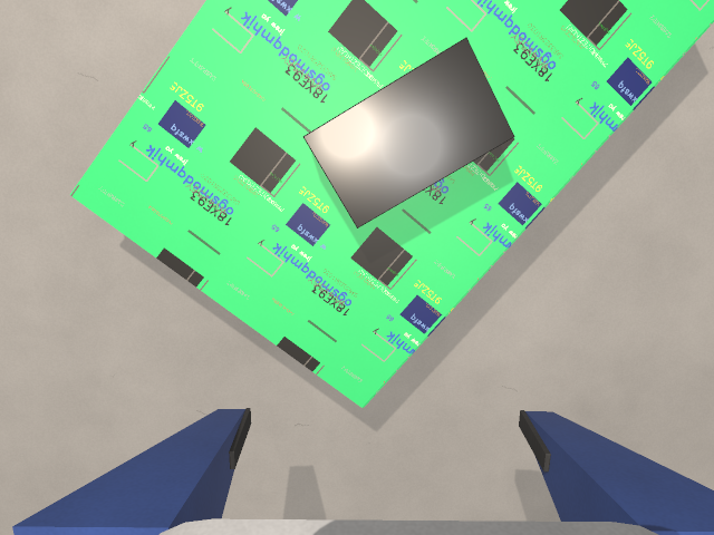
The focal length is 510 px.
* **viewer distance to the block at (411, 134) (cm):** 15.5
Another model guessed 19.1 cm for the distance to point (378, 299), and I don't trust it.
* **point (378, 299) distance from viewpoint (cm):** 18.6
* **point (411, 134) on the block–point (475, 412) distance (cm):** 13.5
